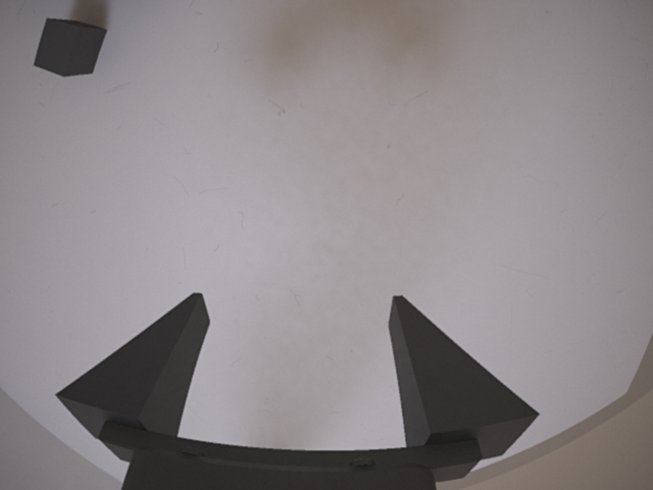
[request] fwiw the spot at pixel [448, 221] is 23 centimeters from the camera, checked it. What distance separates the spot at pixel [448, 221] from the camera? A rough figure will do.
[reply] 23 centimeters
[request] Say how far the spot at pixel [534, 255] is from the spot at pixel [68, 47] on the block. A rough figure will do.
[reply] around 38 centimeters
